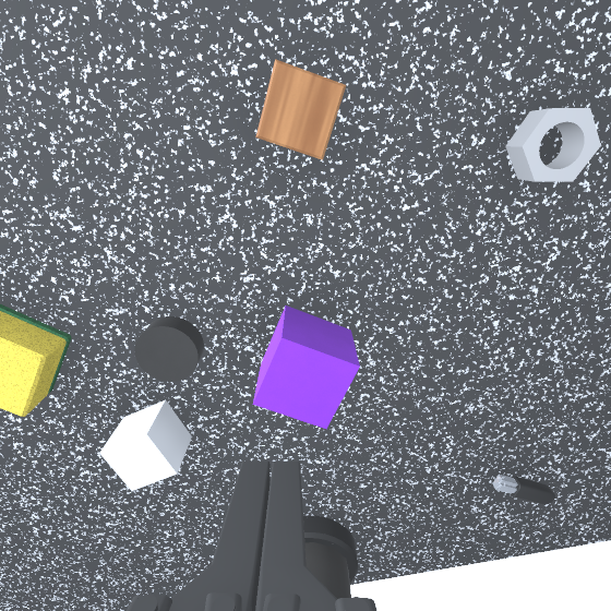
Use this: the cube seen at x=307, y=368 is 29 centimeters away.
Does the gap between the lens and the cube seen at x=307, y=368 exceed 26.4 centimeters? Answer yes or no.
Yes
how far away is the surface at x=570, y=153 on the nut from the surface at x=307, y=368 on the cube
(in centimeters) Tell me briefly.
Straight line: 24.3 centimeters.
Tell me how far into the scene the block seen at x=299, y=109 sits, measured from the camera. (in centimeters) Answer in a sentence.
That's 24.1 centimeters.
